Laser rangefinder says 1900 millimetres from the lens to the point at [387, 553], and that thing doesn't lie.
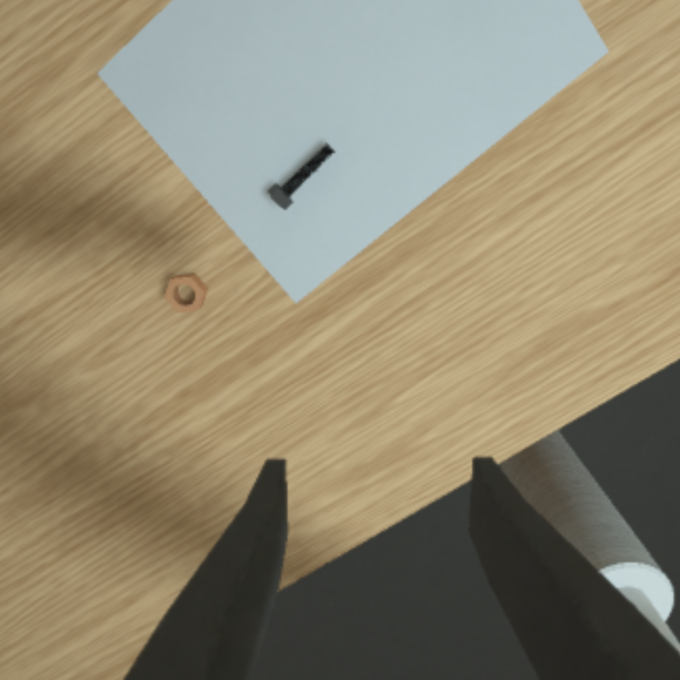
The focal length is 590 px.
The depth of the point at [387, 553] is 1900 millimetres.
